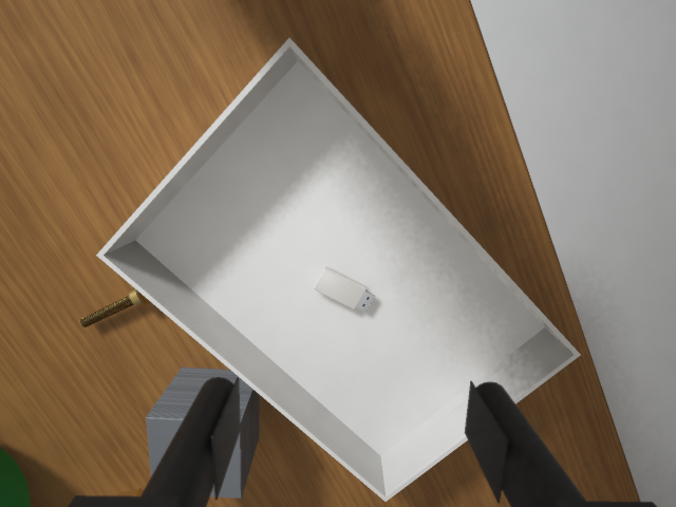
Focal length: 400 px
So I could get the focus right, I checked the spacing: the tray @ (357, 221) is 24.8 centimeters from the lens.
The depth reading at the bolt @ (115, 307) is 25.8 centimeters.
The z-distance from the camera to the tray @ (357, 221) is 24.8 centimeters.
